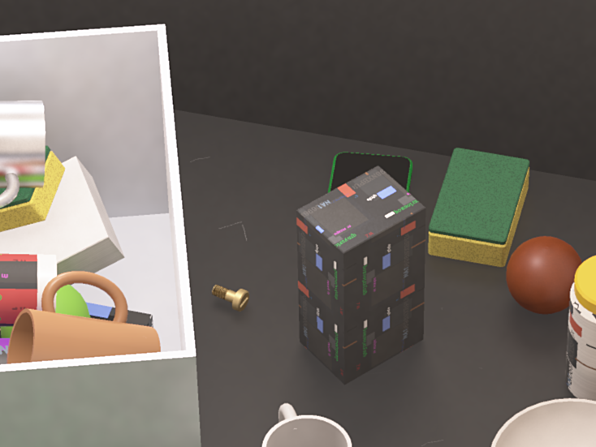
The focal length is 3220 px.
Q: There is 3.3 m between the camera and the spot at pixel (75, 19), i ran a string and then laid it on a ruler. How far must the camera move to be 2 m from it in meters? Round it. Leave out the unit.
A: 1.3
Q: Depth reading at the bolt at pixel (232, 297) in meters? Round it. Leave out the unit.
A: 2.8
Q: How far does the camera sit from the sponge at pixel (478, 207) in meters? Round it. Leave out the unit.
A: 2.9
